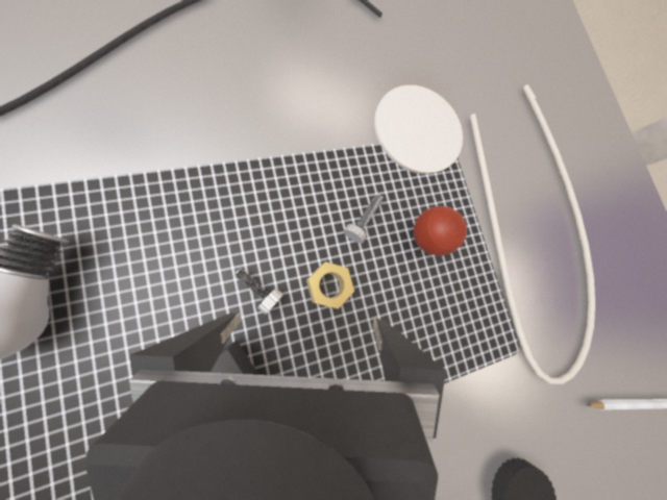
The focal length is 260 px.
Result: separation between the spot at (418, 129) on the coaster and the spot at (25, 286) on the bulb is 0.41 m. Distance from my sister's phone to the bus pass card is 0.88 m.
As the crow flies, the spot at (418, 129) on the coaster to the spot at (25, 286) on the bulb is 0.41 m.
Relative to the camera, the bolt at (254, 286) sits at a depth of 0.25 m.
